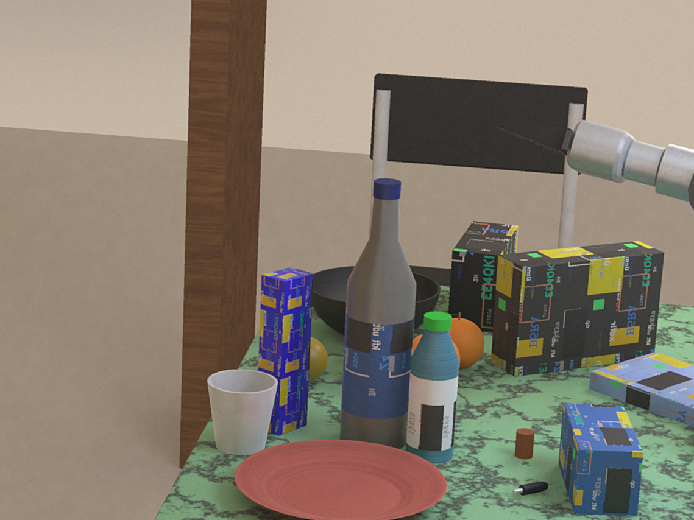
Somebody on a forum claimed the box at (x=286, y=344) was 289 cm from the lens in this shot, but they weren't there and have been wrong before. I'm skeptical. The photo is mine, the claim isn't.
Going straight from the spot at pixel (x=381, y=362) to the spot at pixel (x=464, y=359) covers 31 cm.
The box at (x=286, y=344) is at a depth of 215 cm.
